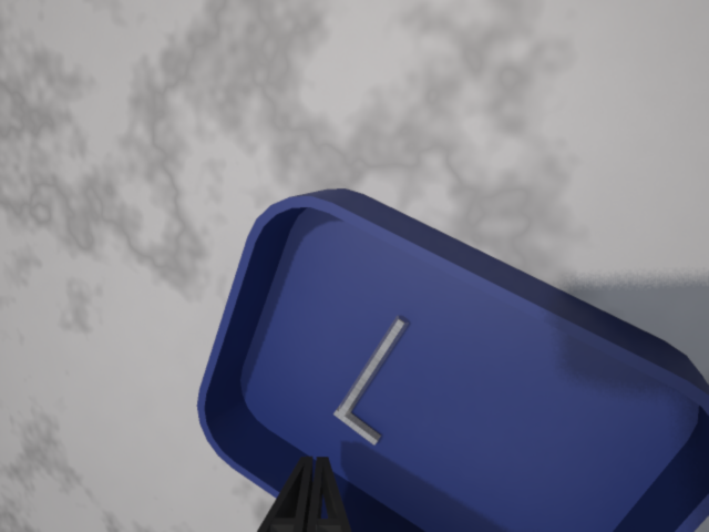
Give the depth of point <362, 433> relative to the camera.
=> around 6.3 inches
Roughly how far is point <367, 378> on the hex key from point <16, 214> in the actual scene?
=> around 6.5 inches
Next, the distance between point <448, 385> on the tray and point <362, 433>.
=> around 1.3 inches
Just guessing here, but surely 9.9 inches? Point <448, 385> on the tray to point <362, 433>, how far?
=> around 1.3 inches
